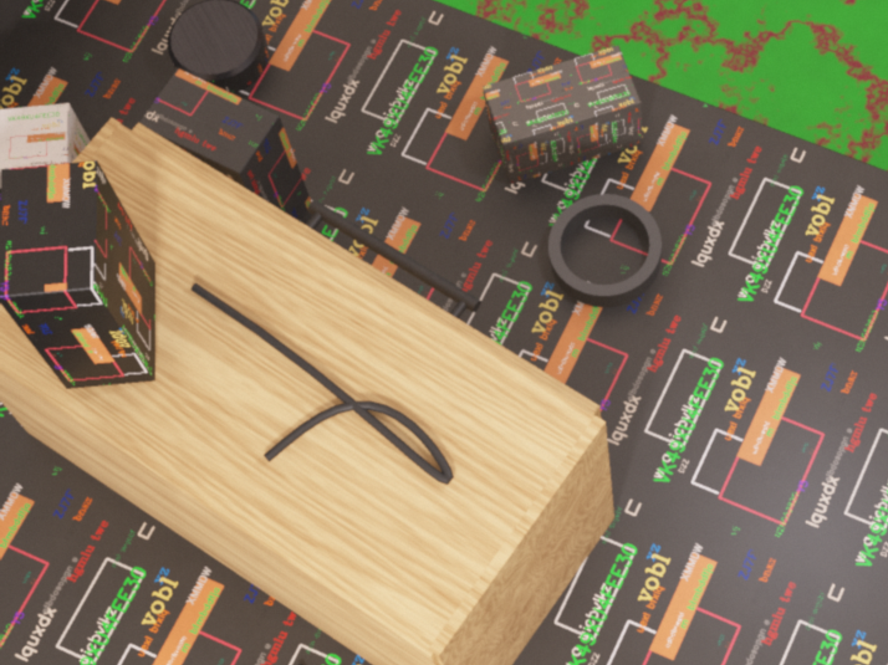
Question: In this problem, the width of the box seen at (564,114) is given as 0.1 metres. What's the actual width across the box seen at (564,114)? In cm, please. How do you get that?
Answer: Physical size = 10.0 cm (given)
No estimate is needed, so the answer is 10.0 cm.
